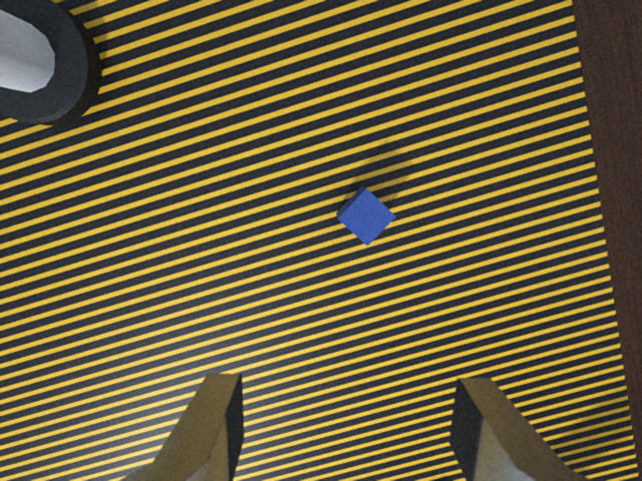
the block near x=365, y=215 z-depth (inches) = 10.6
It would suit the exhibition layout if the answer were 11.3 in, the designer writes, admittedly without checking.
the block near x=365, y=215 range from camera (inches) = 10.6
